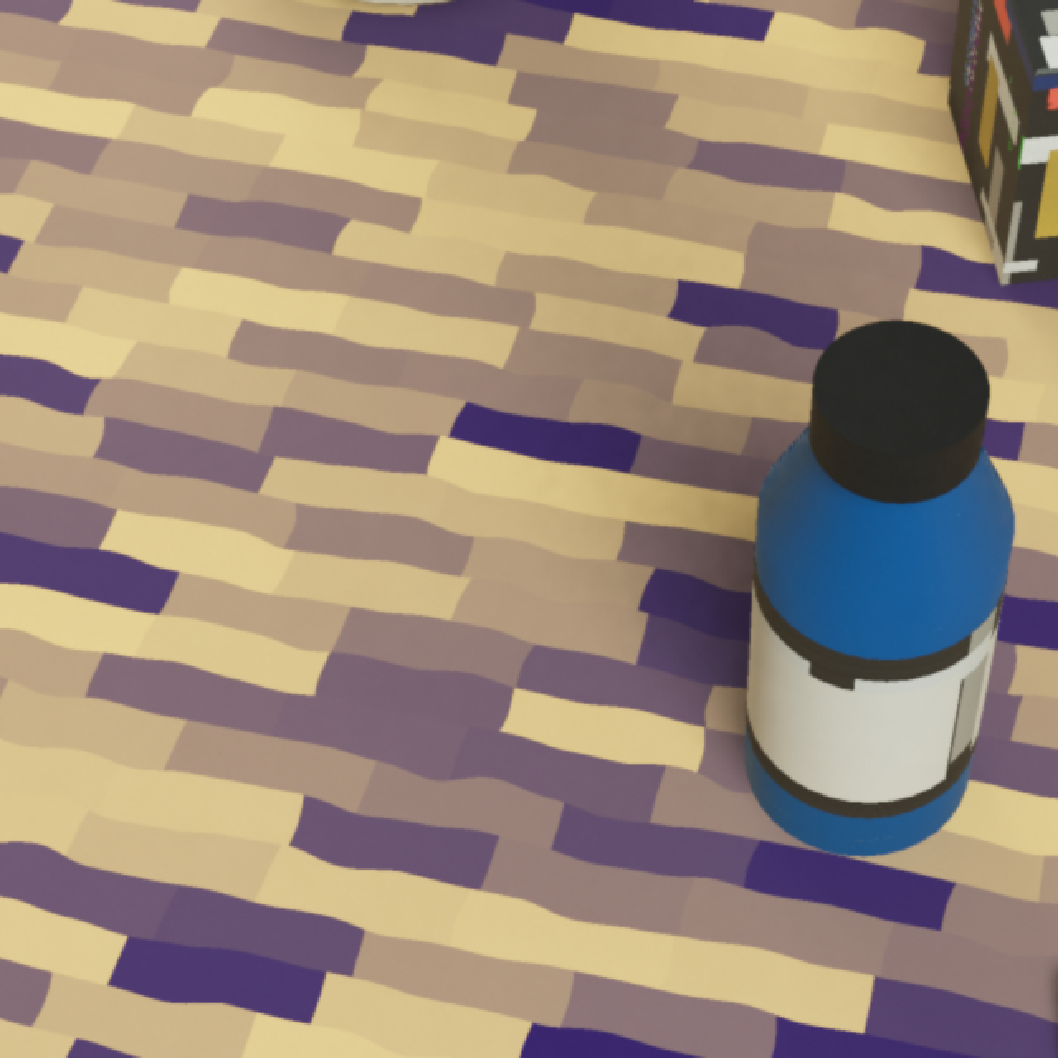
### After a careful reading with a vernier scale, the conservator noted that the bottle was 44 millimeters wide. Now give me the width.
44 millimeters

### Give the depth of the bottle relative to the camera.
437 millimeters

